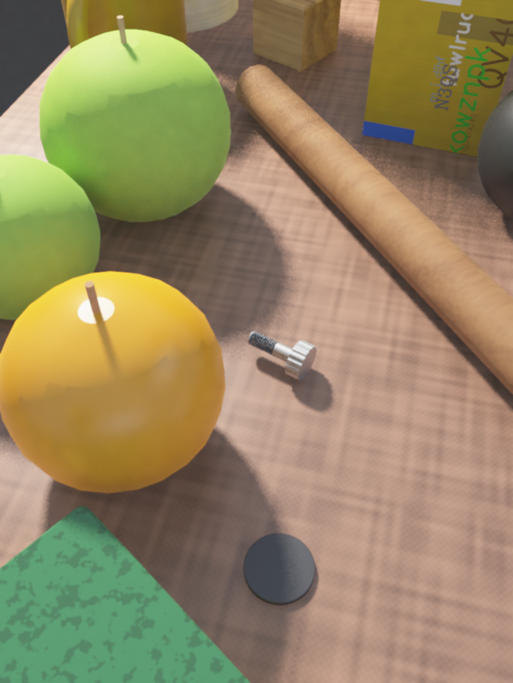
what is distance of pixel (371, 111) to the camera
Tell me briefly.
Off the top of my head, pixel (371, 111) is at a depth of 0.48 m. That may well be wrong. About 0.351 m from the camera.
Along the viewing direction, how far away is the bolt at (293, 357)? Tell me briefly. Roughly 0.242 m from the viewpoint.
